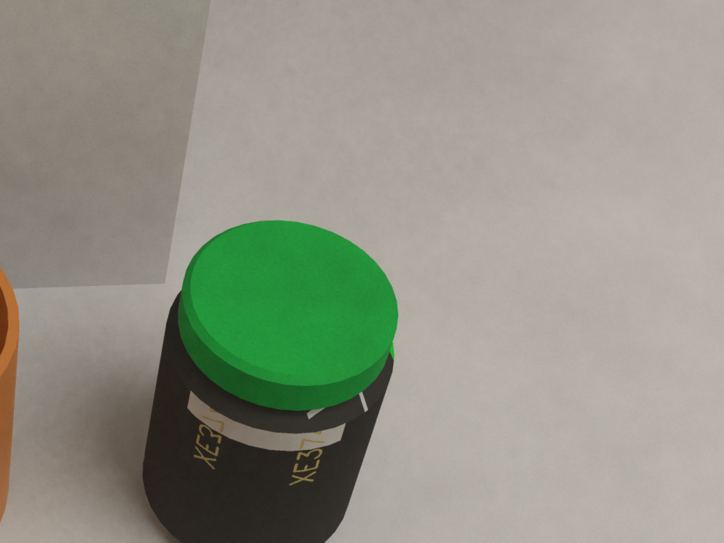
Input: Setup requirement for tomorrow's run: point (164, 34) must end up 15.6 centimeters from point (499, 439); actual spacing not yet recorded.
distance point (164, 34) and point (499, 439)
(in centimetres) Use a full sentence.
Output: Point (164, 34) and point (499, 439) are 18.1 centimeters apart.
